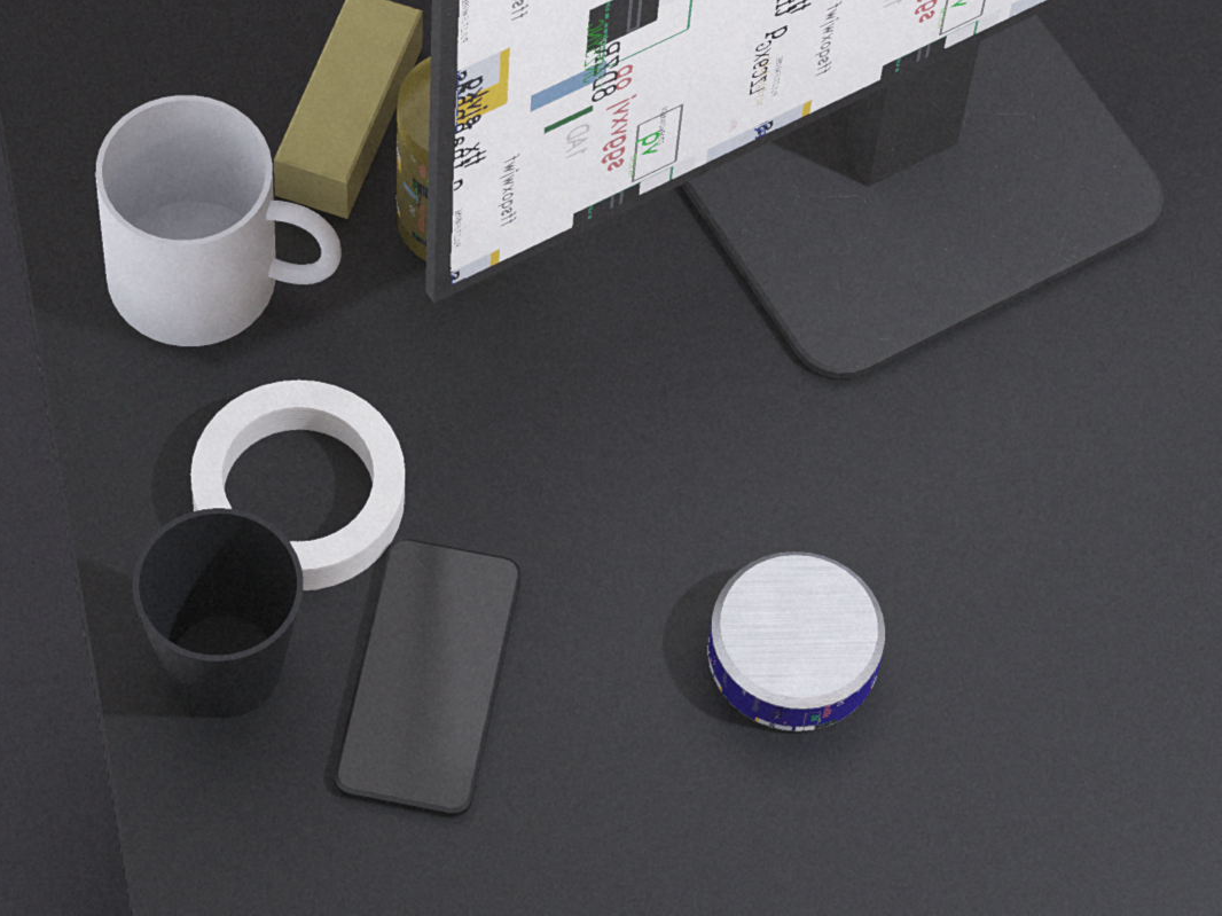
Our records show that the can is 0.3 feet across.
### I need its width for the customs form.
0.3 feet

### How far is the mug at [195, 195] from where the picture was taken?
8.1 feet

